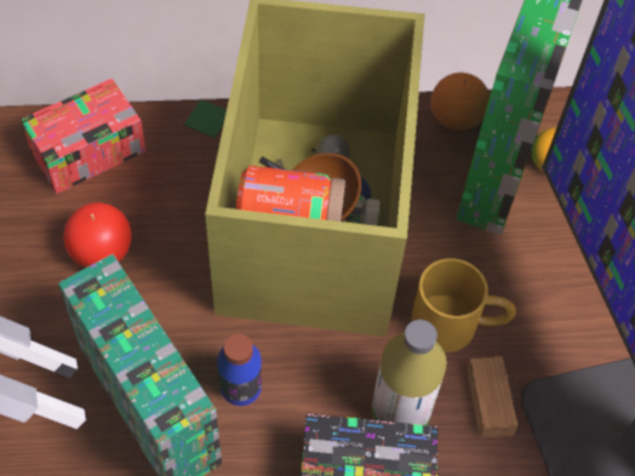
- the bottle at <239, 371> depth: 111.6 cm
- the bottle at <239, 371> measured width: 4.5 cm
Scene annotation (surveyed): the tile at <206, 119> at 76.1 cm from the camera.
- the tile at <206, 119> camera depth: 76.1 cm
